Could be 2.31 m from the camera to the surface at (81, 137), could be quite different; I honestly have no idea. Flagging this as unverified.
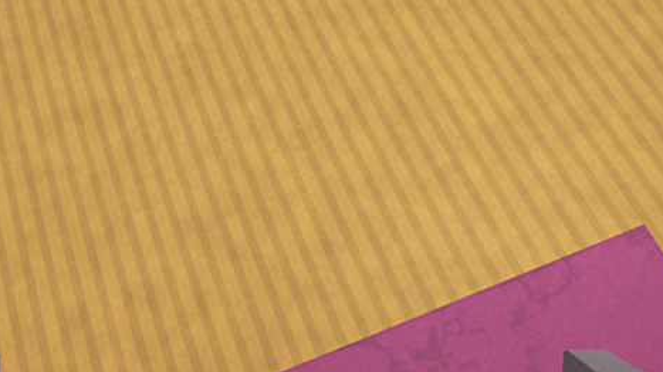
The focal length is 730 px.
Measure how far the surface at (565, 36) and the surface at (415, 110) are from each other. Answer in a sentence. The 3D distance between the surface at (565, 36) and the surface at (415, 110) comes to 0.36 m.
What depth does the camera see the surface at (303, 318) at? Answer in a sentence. Measured from the camera, the surface at (303, 318) is 1.3 m away.
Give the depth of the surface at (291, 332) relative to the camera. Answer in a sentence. The scene depth at the surface at (291, 332) is 1.29 m.
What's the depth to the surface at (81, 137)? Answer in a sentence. The range from the camera to the surface at (81, 137) is 1.5 m.
